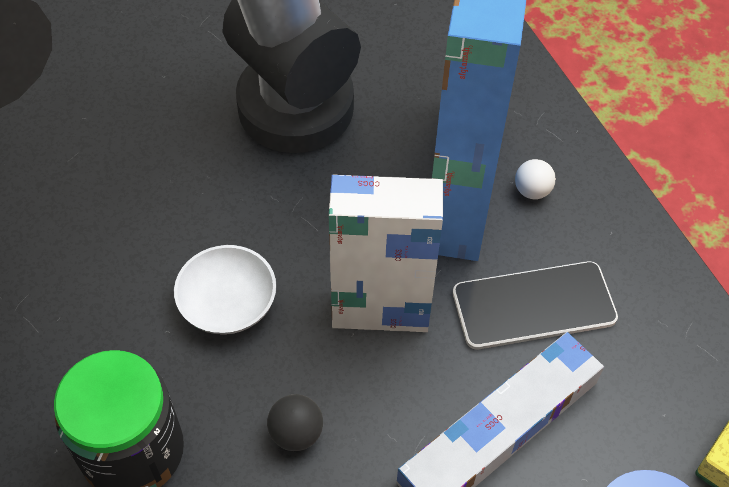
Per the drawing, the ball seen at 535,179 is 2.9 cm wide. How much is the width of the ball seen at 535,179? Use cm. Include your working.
True span = 2.9 cm, as given
So the width is 2.9 cm.
